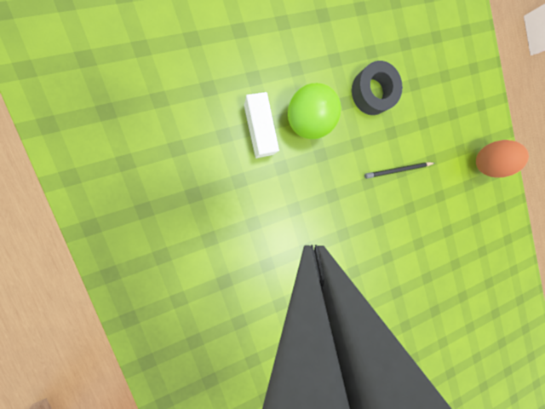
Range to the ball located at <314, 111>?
22.2 cm
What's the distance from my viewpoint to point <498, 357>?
36.6 cm
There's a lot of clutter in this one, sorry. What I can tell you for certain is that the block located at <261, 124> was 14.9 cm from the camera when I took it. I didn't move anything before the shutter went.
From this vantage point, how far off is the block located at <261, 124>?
14.9 cm
